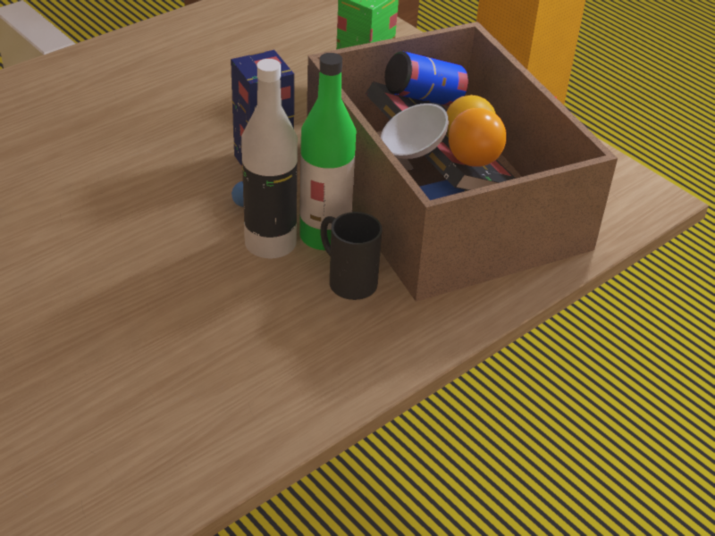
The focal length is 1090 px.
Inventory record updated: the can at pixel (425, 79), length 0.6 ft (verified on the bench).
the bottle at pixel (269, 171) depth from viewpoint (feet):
6.6
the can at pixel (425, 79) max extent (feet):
0.6
